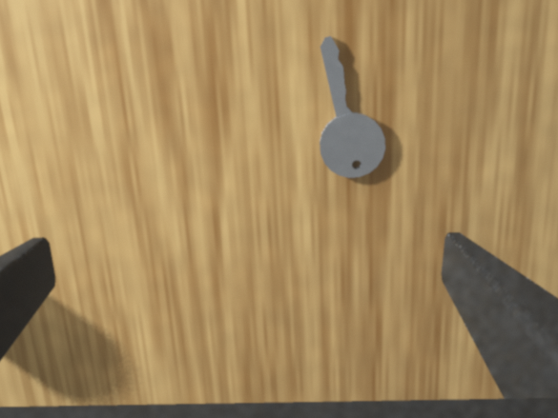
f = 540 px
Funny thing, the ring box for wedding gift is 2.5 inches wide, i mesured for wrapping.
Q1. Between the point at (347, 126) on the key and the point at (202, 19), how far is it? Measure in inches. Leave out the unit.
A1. 2.9

